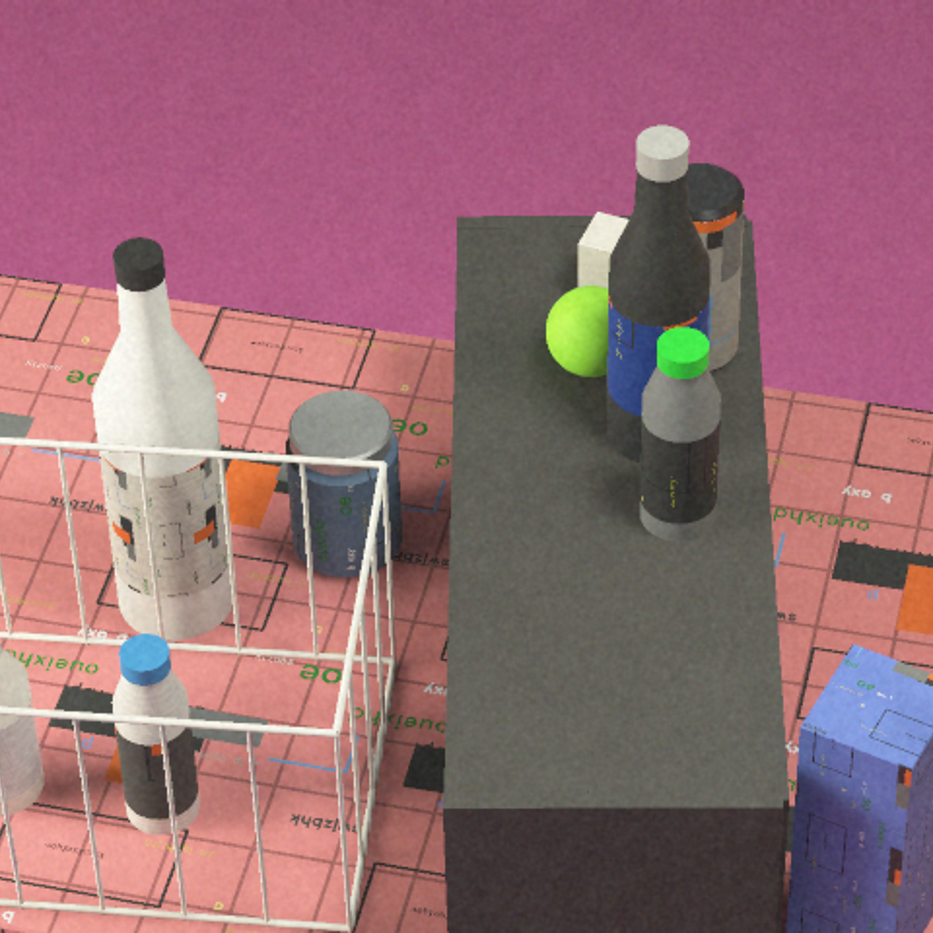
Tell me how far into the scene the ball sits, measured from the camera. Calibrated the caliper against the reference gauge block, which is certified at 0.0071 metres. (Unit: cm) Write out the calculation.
Real span ≈ 3.9 cm
Edge pixels: (547, 331), (607, 331)
Span in the image = 607 − 547 = 60 px
Focal length ≈ 3620 px
Depth = focal length × real span / span in the image = 3620 × 3.9 / 60 = 235.3 cm
